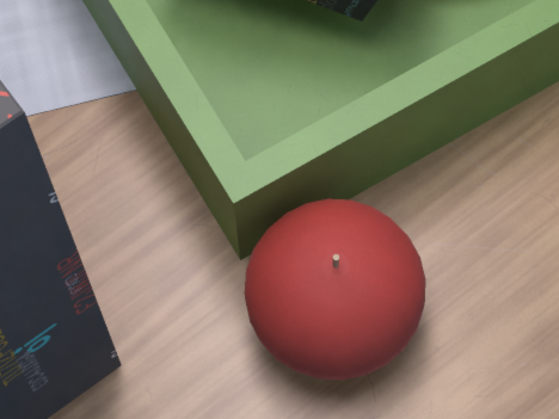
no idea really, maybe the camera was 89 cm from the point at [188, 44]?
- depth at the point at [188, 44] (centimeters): 86.2
